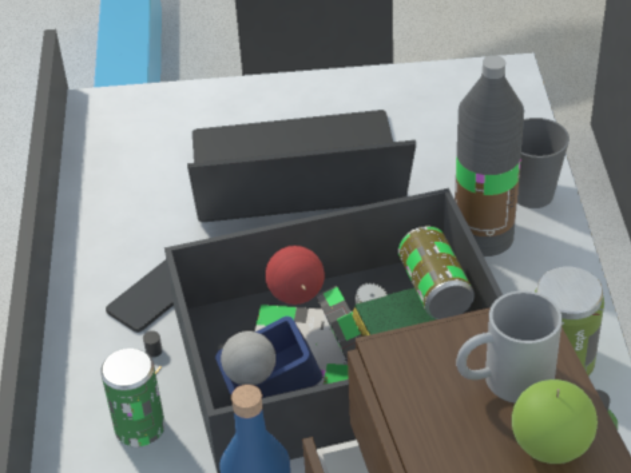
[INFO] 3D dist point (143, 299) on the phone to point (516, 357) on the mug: 0.7 m
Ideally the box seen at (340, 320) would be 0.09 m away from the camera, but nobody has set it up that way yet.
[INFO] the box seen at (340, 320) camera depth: 1.68 m
